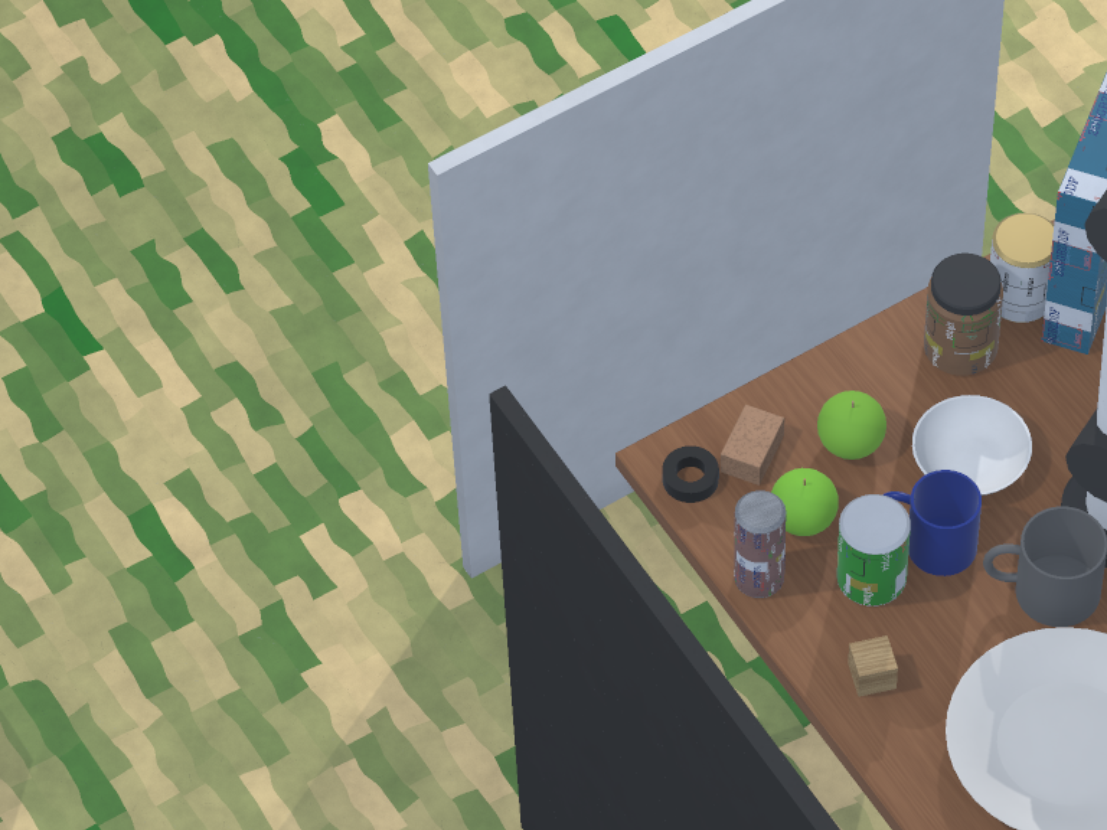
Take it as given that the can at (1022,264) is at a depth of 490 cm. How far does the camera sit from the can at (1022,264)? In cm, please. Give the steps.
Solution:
Distance ≈ 490.0 cm, as given
So the depth is 490.0 cm.
